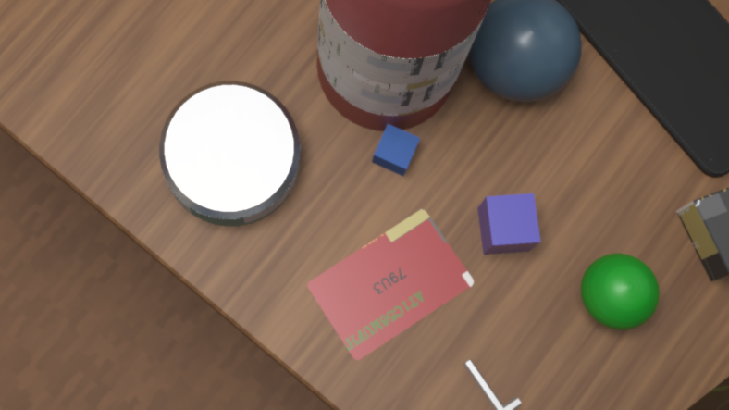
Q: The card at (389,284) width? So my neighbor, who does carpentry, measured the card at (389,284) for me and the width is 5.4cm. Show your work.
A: True size = 5.4 cm (your figure)
No estimate is needed, so the answer is 5.4 cm.
